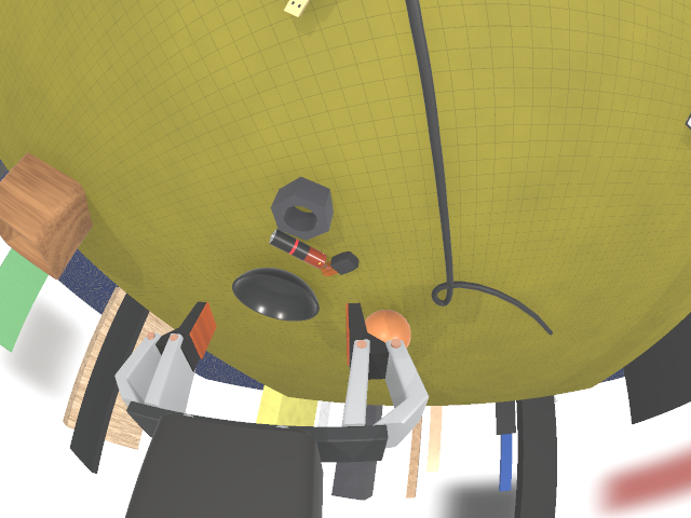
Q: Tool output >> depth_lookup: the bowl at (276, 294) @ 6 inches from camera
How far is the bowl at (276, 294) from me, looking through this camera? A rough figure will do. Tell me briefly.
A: 6 inches from the camera.
